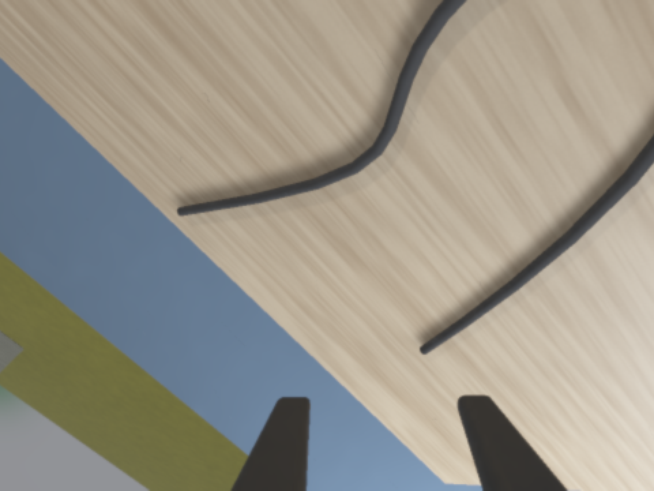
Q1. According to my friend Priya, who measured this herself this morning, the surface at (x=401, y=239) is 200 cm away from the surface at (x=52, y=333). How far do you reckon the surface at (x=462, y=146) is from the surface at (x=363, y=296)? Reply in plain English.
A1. I get 6.3 cm.

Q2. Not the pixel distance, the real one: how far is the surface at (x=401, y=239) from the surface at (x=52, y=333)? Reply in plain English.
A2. 200 cm, as you mentioned.

